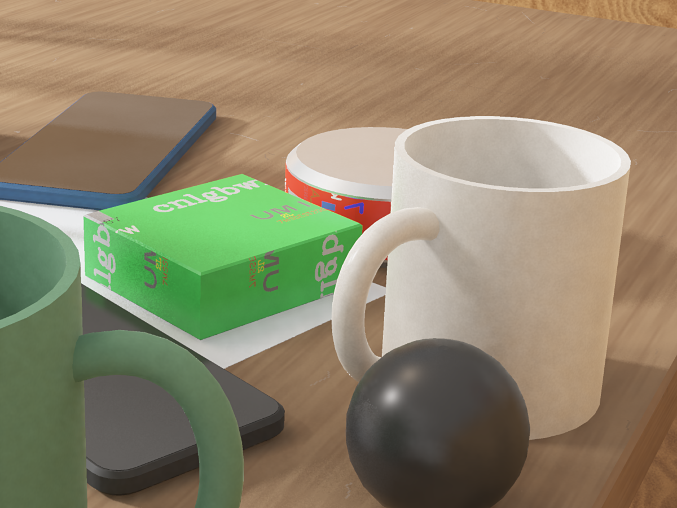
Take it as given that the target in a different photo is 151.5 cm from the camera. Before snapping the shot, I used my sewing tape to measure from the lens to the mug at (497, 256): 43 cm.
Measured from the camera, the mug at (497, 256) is 43 cm away.
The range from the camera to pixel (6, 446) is 29.2 cm.
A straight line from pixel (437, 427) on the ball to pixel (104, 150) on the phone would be 33.6 cm long.
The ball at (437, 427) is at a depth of 37.9 cm.
